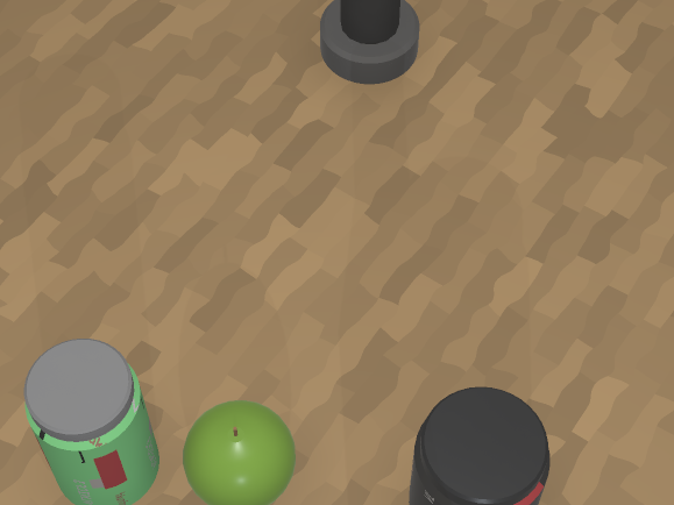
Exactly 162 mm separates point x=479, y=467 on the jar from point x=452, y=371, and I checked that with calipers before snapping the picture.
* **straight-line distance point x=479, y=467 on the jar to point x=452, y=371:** 162 mm
